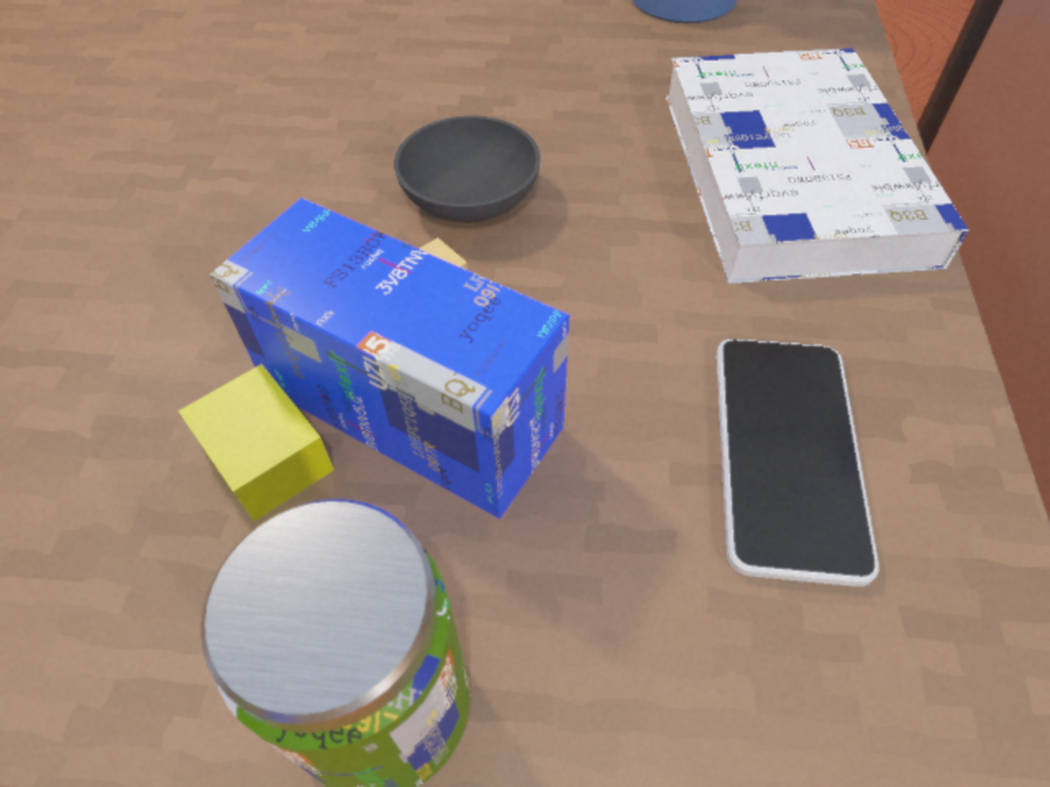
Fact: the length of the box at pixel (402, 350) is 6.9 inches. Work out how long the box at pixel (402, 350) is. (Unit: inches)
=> 6.9 inches
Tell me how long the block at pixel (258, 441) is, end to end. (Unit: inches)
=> Approximately 2.6 inches
